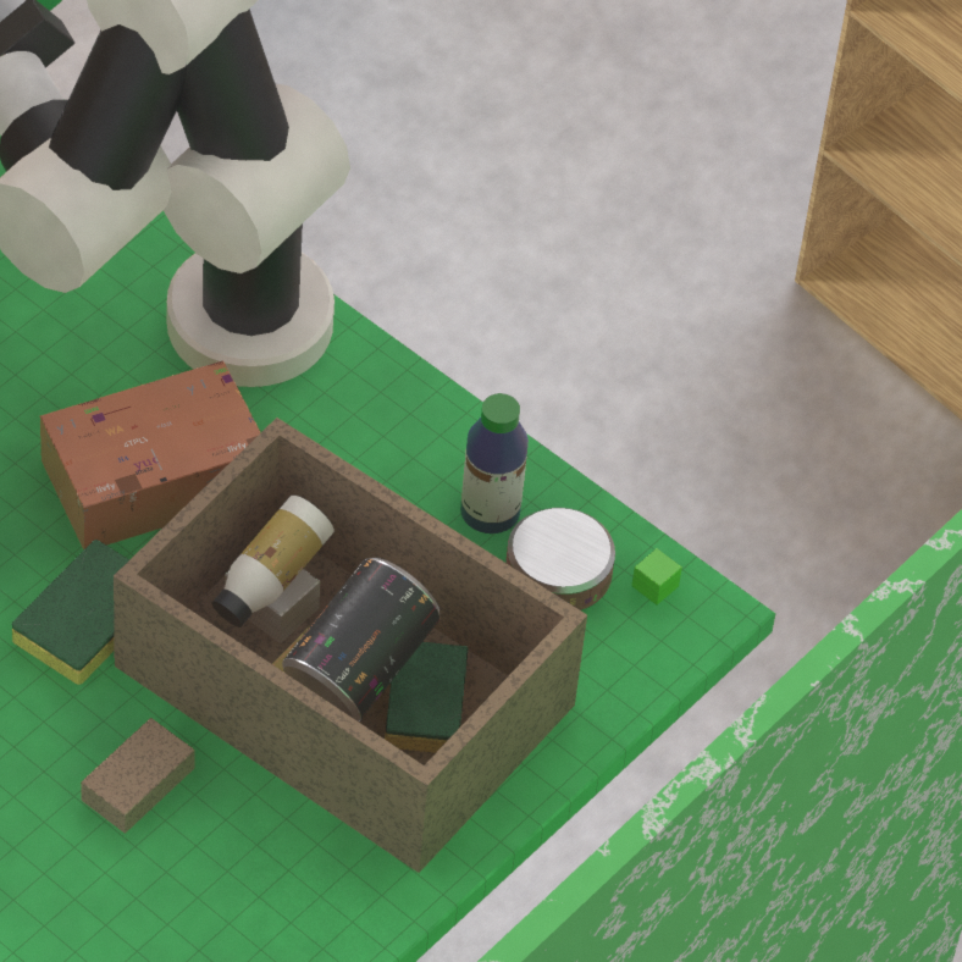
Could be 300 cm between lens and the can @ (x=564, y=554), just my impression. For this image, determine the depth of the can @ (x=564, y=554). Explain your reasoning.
Real span ≈ 8.7 cm
Opposite edges: (519, 521), (611, 579)
Span in pixels = √((611 − 519)² + (579 − 521)²) = 109 px
Focal length ≈ 4250 px
Depth = focal length × real span ÷ span in pixels = 4250 × 8.7 ÷ 109 = 339.2 cm
